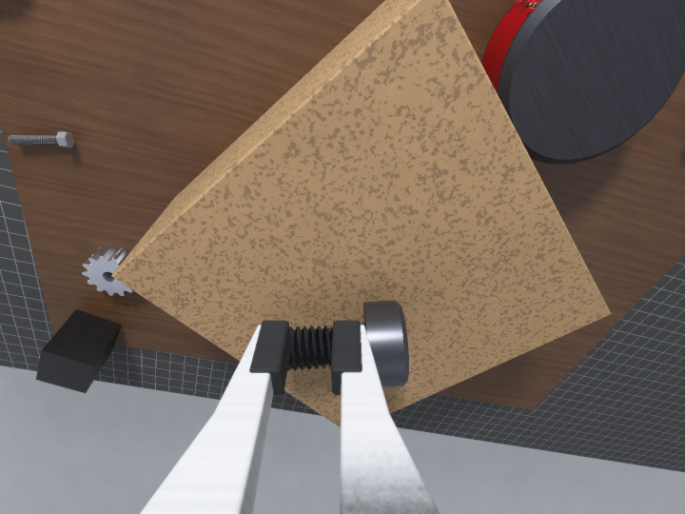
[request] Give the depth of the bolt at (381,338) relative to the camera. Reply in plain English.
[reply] The range from the camera to the bolt at (381,338) is 0.147 metres.
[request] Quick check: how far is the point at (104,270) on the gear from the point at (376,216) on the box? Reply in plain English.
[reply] The segment joining the point at (104,270) on the gear and the point at (376,216) on the box has a length of 0.205 metres.
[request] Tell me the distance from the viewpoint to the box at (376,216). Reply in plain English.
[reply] The z-distance from the camera to the box at (376,216) is 0.149 metres.
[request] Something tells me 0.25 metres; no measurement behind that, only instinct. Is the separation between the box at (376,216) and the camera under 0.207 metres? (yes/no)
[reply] Yes.
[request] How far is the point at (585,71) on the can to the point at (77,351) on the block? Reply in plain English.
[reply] Taking depth into account, the point at (585,71) on the can and the point at (77,351) on the block are 0.351 metres apart.
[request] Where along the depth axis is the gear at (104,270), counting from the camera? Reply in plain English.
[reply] Seen from the camera, the gear at (104,270) lies at a depth of 0.25 metres.
